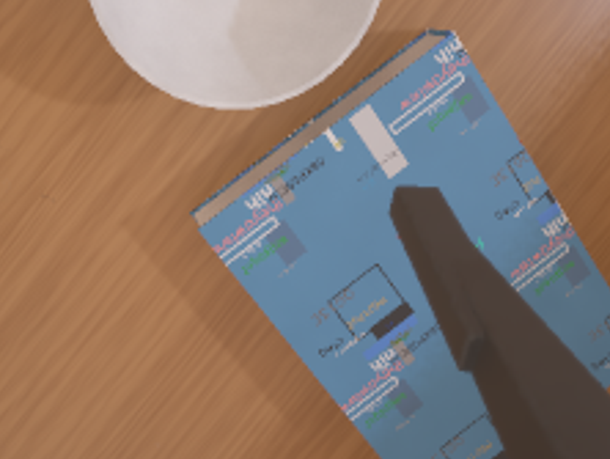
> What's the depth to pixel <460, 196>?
About 0.374 m.
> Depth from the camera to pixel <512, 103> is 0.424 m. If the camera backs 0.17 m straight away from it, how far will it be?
0.594 m.
